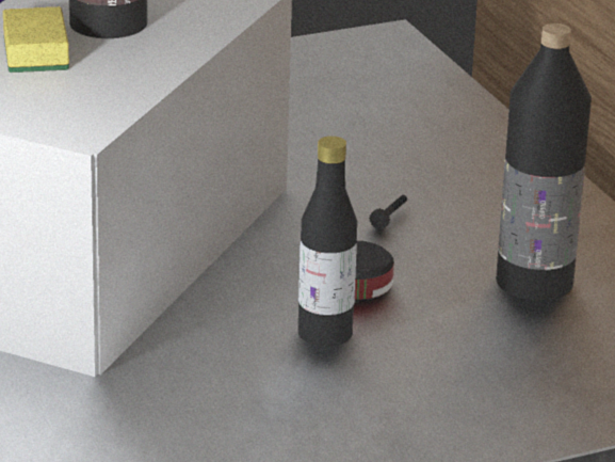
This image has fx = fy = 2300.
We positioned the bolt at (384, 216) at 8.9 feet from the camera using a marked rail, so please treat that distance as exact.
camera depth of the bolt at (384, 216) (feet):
8.9
